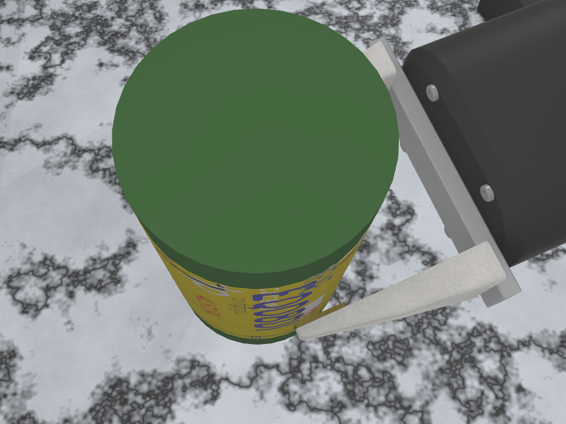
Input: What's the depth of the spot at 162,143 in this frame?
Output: 0.129 meters.
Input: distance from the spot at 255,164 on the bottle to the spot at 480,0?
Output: 0.463 meters.
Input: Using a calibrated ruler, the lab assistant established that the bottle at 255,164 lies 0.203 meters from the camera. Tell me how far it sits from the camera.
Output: 0.203 meters.
